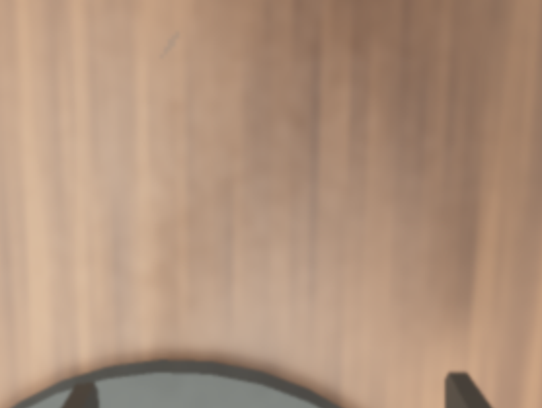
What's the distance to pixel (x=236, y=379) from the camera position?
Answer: Roughly 0.122 meters
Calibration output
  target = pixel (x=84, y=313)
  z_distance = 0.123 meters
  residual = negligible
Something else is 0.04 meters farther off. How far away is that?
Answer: 0.163 meters
